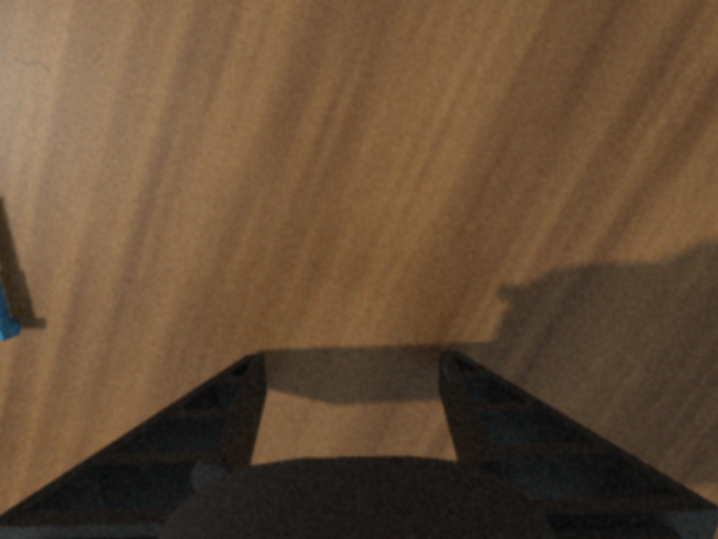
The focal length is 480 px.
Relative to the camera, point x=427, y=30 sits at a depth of 9.3 centimeters.
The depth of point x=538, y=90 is 9.8 centimeters.
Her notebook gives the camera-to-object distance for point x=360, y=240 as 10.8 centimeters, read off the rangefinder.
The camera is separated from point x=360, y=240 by 10.8 centimeters.
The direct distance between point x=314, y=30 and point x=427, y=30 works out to 2.2 centimeters.
